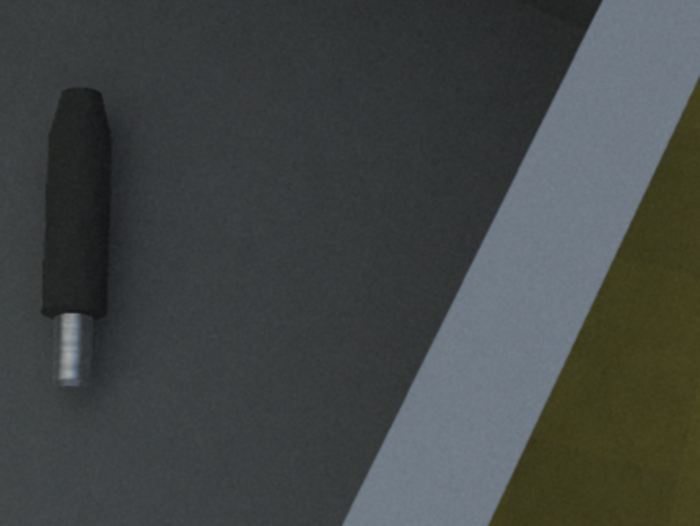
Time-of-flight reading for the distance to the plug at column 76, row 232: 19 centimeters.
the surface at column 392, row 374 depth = 19 centimeters
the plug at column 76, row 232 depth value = 19 centimeters
